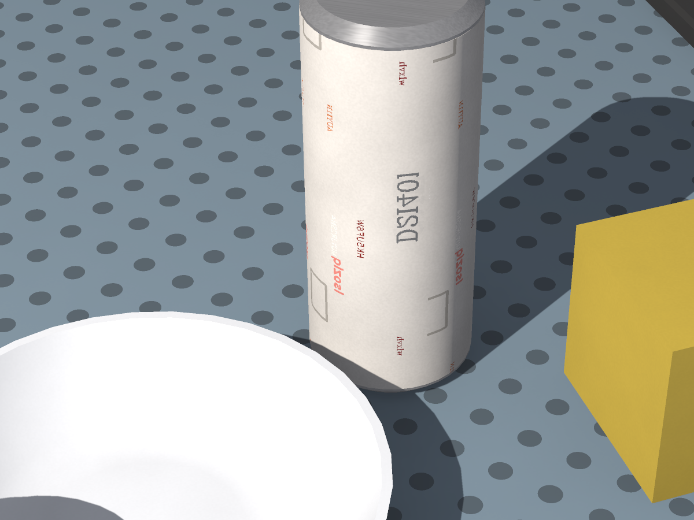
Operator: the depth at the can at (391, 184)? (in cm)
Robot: 50.4
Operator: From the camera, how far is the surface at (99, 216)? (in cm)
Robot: 63.6
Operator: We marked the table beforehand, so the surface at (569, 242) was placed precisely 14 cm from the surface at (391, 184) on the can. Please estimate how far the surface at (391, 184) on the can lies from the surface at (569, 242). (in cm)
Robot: 14
